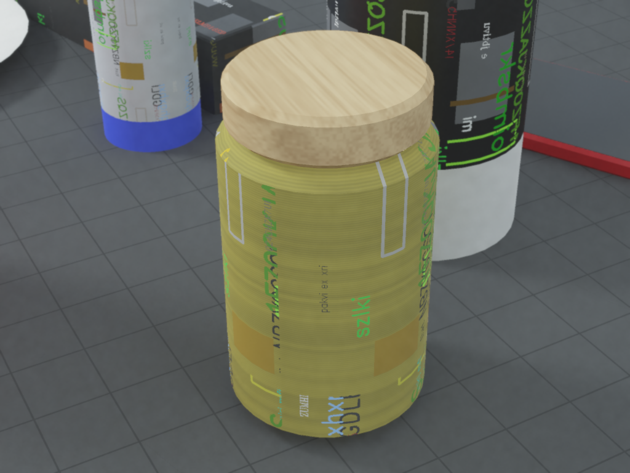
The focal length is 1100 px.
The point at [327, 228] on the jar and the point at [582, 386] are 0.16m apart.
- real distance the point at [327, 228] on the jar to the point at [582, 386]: 0.16m
